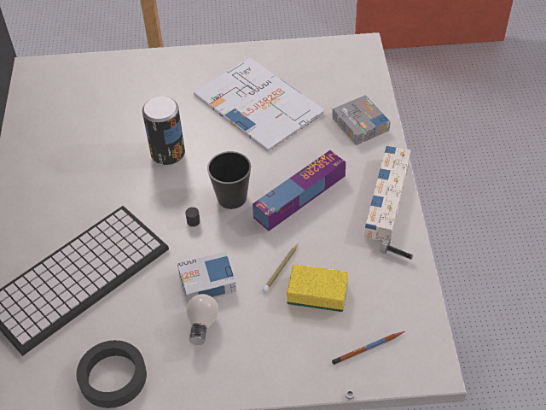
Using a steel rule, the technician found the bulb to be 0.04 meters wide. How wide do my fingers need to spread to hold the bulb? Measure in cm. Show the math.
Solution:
Actual size = 4.0 cm (as stated)
There's nothing to calculate: the width is 4.0 cm.
